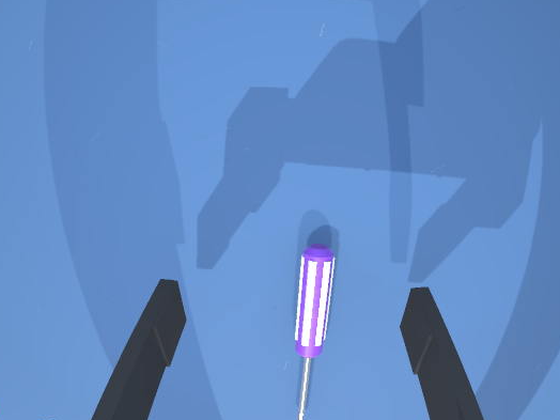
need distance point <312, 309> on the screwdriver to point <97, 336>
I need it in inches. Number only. 5.6
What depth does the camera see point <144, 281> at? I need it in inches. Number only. 6.8
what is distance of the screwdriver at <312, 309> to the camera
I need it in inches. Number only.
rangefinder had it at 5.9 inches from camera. 5.9
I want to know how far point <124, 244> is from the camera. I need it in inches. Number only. 6.6
